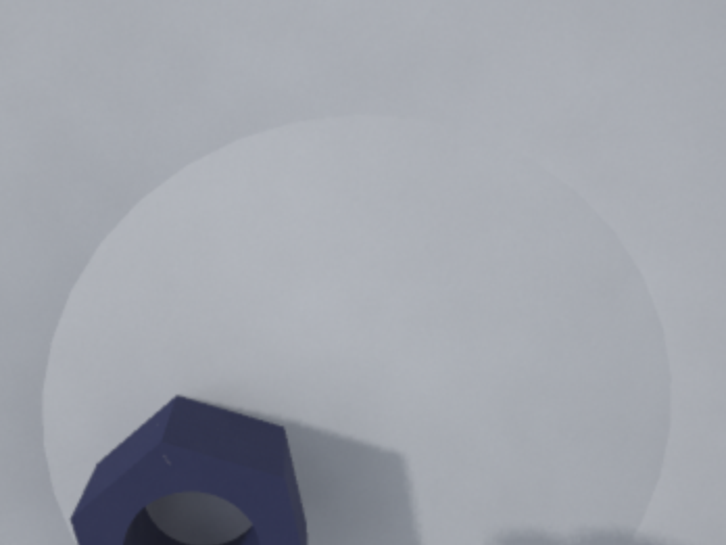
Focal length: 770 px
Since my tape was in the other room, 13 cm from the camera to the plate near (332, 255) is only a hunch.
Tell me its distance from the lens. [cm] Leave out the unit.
14.4

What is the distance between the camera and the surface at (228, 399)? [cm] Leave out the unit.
14.9

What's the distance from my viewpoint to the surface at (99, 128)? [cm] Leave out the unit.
12.9

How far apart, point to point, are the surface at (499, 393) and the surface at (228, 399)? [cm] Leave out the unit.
5.4

